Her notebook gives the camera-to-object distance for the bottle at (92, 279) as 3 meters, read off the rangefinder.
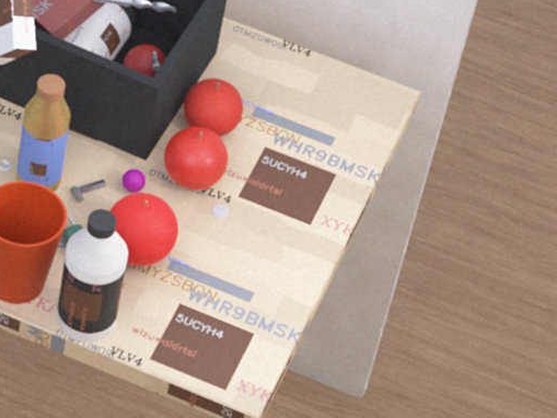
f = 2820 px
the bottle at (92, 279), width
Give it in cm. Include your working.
Depth = 300.0 cm (given)
Edges: (63, 270), (123, 280)
Size in pixels = √((123 − 63)² + (280 − 270)²) = 61 px
True size = depth × size in pixels ÷ focal length = 300.0 × 61 ÷ 2820 = 6.5 cm
